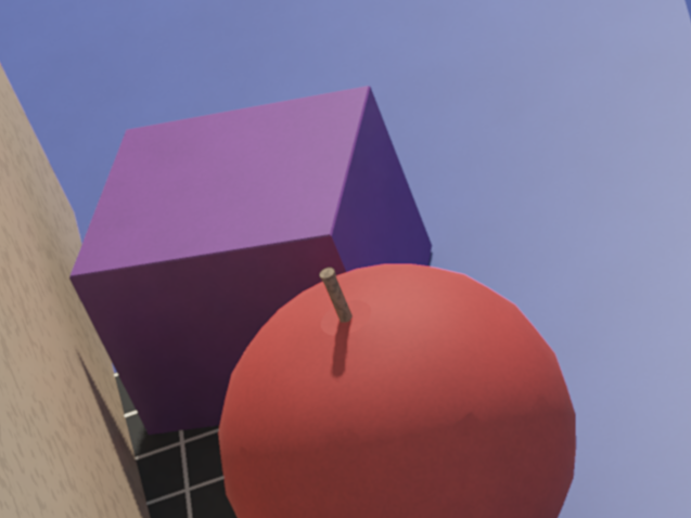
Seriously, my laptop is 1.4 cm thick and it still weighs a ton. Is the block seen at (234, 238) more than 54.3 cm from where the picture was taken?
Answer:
No
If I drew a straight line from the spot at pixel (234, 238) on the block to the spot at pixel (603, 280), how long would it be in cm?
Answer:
7.9
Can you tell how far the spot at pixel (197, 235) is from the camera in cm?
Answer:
46.1
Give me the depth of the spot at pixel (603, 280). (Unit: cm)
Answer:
48.2
